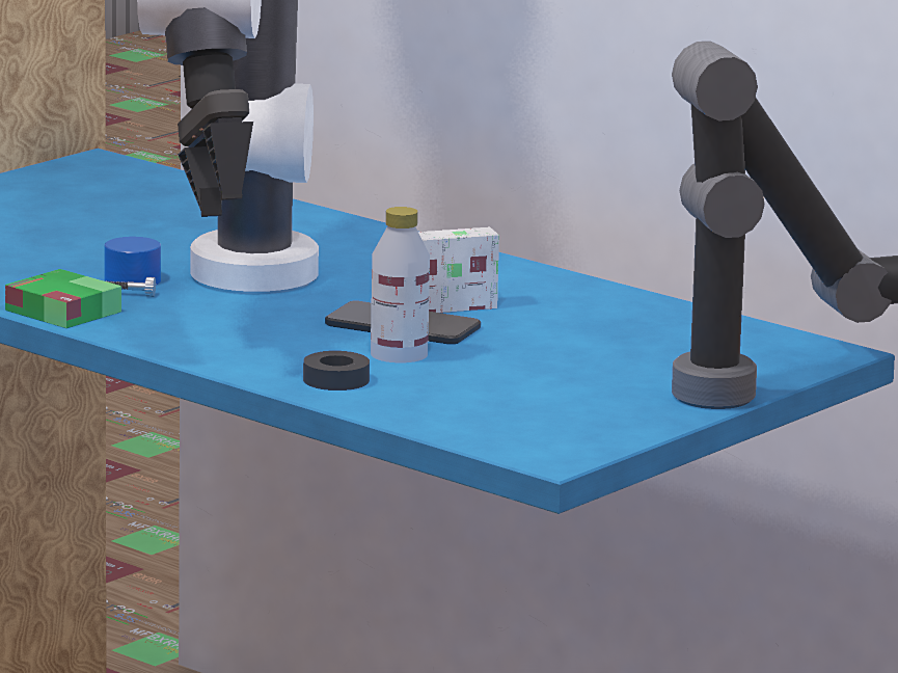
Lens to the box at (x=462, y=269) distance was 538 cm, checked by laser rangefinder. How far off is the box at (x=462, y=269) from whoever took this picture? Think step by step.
Distance from the camera ≈ 538.0 cm (from the question)
Answer: 538.0 cm
